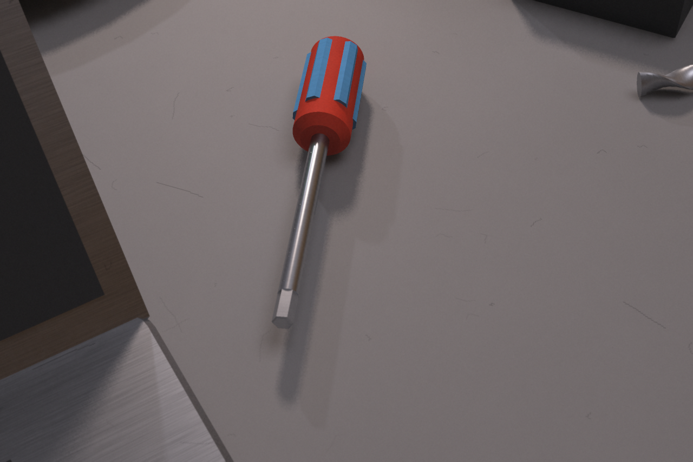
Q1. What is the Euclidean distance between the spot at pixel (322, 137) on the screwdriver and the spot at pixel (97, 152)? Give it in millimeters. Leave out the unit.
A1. 79

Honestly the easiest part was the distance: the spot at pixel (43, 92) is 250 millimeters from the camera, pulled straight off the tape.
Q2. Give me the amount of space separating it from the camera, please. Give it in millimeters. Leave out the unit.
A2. 250

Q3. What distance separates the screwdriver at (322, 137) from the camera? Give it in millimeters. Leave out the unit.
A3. 312

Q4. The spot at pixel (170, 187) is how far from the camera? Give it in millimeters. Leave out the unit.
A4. 318

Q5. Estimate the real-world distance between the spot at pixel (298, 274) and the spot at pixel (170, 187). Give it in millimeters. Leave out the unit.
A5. 65

